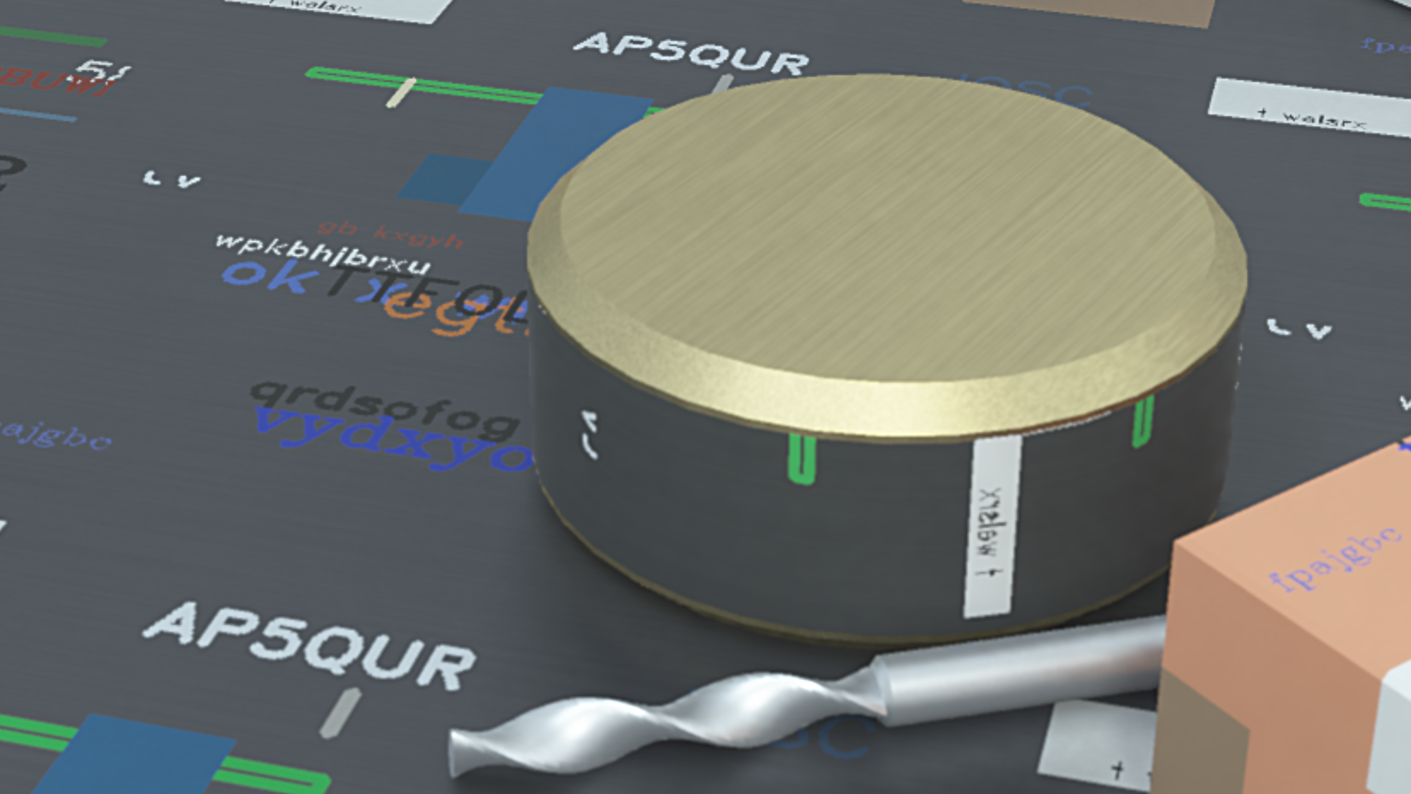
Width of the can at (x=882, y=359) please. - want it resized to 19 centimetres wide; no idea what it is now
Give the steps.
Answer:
Distance from the camera ~ 32.8 cm
Opposite edges: (529, 362), (1239, 362)
Size in pixels = 1239 - 529 = 710 px
Focal length ~ 2850 px
Real size = distance from the camera * size in pixels / focal length = 32.8 * 710 / 2850 = 8.2 cm
